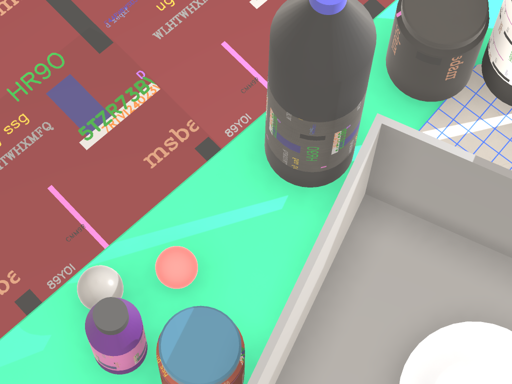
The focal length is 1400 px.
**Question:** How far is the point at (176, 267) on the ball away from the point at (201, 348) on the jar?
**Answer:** 11.8 cm

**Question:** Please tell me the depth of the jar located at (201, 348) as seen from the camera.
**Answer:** 118.8 cm

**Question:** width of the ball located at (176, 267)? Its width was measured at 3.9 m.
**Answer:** I think there's been a mix-up: it looks like 3.9 cm, not 3.9 m.

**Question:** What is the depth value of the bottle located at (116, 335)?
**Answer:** 120.1 cm

